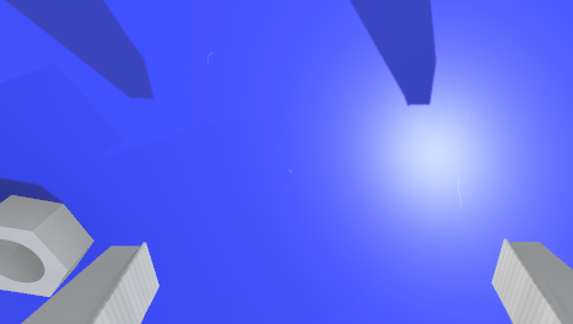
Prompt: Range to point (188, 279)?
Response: 7.6 in

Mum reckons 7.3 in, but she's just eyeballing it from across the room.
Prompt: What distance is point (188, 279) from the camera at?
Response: 7.6 in

